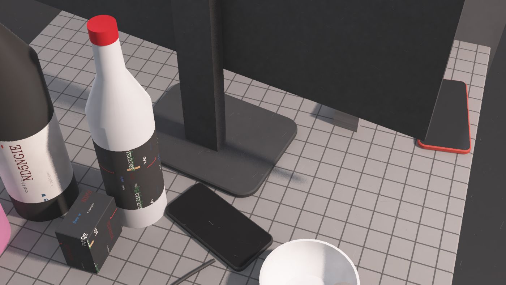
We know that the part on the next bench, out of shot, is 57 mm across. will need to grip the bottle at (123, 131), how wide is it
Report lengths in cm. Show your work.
Depth ≈ 72.4 cm
Opposite edges: (89, 129), (152, 113)
Size in pixels = √((152 − 89)² + (129 − 113)²) = 65 px
Focal length ≈ 630 px
Real size = depth × size in pixels ÷ focal length = 72.4 × 65 ÷ 630 = 7.5 cm
